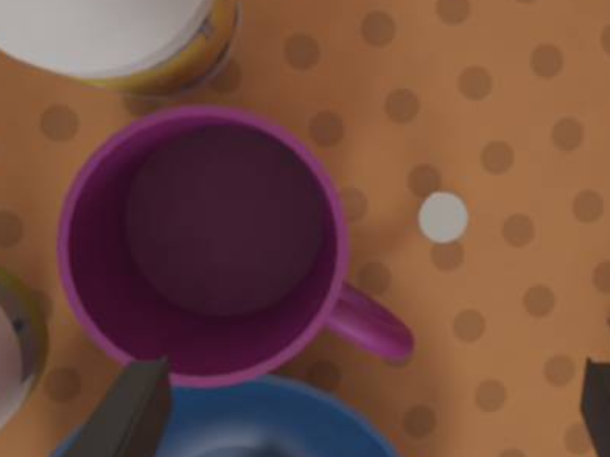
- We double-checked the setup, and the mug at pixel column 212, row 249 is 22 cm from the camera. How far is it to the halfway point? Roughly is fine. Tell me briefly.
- That comes to 11 cm.
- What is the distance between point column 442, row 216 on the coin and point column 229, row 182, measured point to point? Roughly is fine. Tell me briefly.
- Straight line: 6 cm.
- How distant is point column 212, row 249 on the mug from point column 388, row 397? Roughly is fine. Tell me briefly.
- Straight line: 7 cm.
